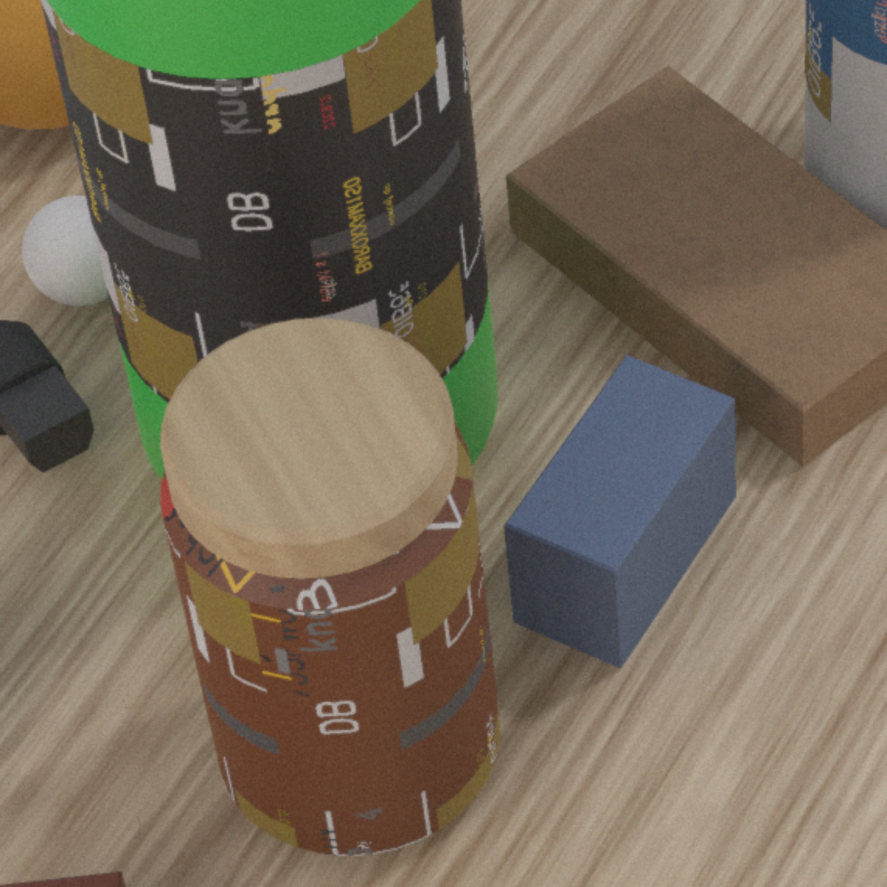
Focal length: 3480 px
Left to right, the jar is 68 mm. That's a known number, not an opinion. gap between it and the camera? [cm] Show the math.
Actual size = 6.8 cm (from the question)
Edge pixels: (186, 619), (481, 553)
Apparent size = sqrt((481 - 186)**2 + (619 - 553)**2) = 302 px
Depth = focal length * actual size / apparent size = 3480 * 6.8 / 302 = 78.4 cm
